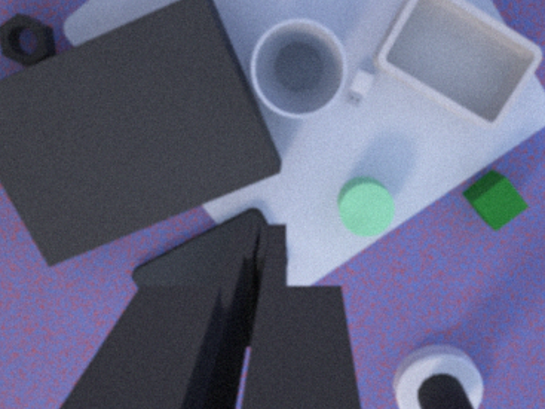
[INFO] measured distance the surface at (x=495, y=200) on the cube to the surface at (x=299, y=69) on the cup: 21.2cm
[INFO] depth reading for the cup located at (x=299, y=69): 49.4cm
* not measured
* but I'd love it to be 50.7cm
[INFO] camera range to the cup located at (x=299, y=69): 49.4cm
